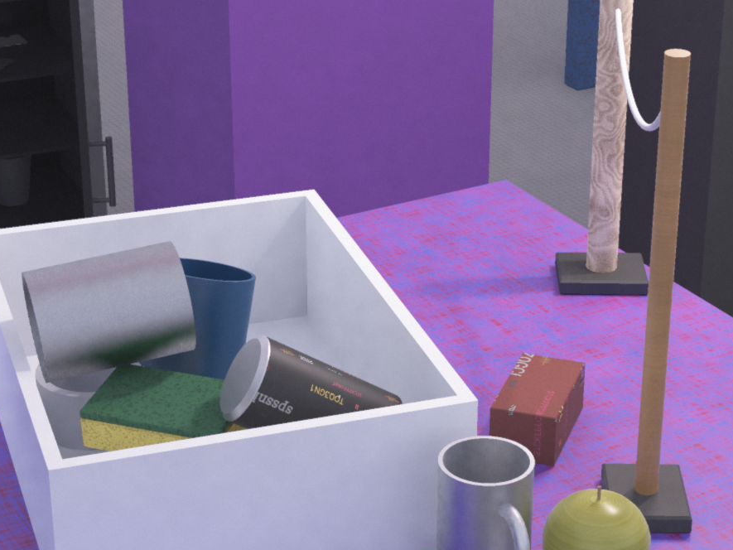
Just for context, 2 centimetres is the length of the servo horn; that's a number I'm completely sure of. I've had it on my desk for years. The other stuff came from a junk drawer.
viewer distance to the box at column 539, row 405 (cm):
147
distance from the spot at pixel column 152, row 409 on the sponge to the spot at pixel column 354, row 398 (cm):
15
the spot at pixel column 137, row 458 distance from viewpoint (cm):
125
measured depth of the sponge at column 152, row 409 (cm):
137
